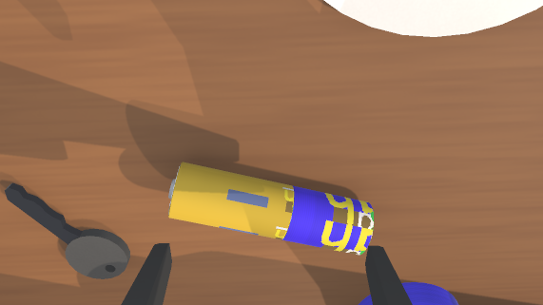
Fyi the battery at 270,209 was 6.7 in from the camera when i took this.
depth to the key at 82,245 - 8 in.
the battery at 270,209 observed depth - 6.7 in.
